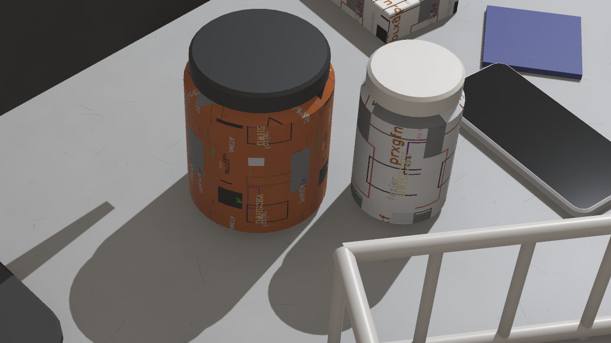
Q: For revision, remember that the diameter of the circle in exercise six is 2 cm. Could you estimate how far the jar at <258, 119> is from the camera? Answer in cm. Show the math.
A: Real size ≈ 8.5 cm
Edge pixels: (185, 120), (331, 120)
Size in the image = 331 - 185 = 146 px
Focal length ≈ 1080 px
Depth = focal length * real size / size in the image = 1080 * 8.5 / 146 = 62.9 cm
